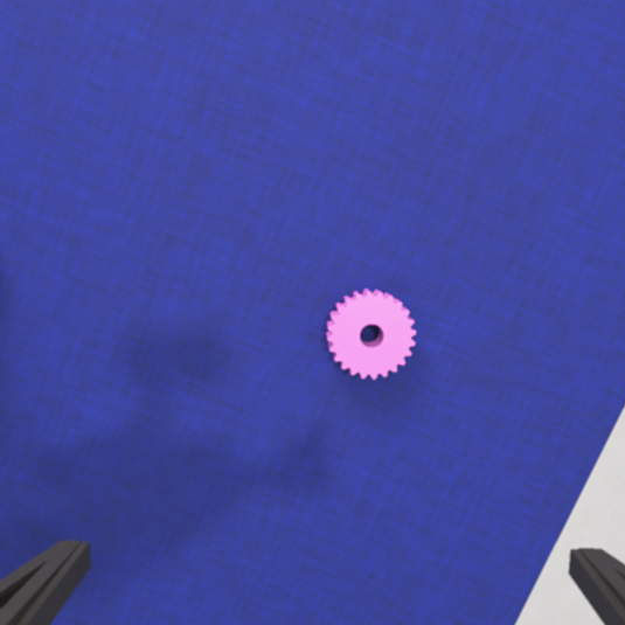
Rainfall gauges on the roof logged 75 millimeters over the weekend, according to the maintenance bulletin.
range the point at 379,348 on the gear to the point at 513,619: 227 millimeters
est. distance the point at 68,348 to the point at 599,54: 392 millimeters
